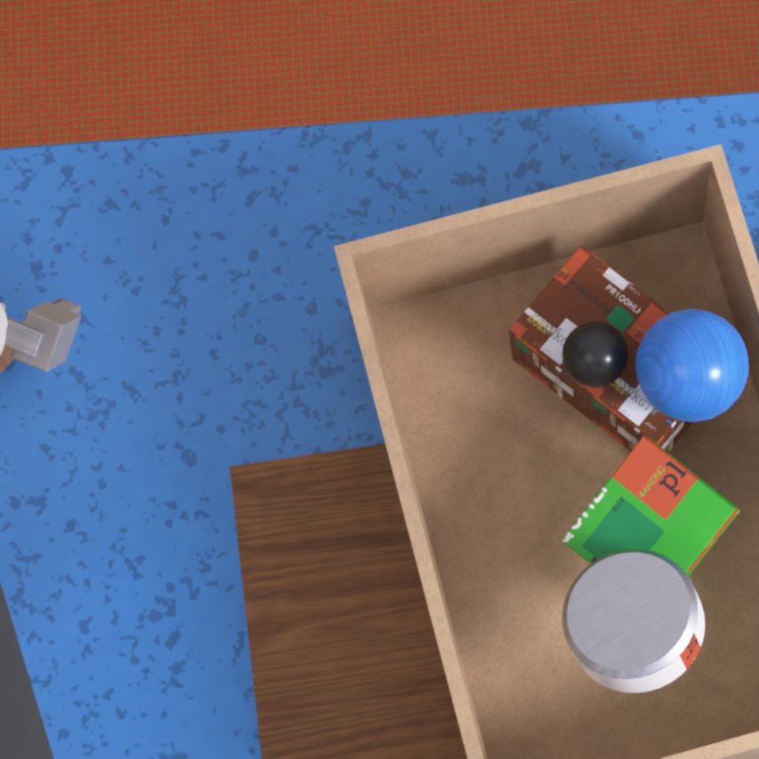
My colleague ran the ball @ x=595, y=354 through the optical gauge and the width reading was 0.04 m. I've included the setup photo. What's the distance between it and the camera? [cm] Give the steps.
Physical span = 4.0 cm (from the question)
Edge pixels: (562, 354), (627, 354)
Apparent span = 627 - 562 = 65 px
Focal length ≈ 2220 px
Depth = focal length × physical span / apparent span = 2220 × 4.0 / 65 = 136.6 cm
